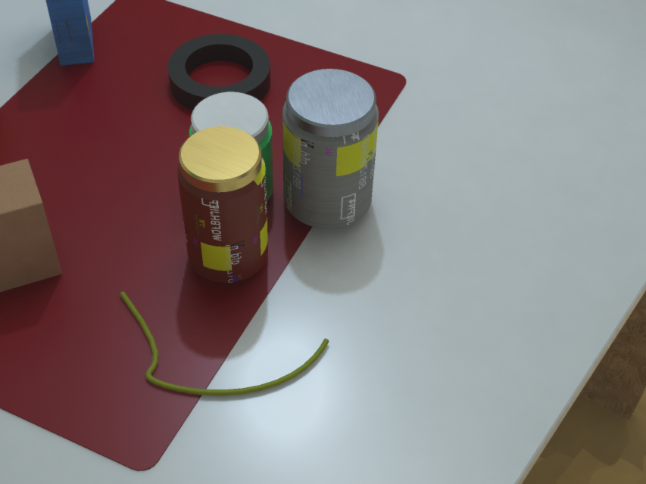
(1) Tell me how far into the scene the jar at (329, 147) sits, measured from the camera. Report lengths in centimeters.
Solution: Estimated at 87.7 cm.
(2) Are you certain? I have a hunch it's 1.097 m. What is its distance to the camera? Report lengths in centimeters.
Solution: The depth is 87.7 cm.
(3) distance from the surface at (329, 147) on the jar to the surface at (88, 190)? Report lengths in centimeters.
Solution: It's about 27.3 cm.
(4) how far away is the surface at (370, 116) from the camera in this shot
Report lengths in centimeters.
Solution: Its depth is about 88.1 cm.
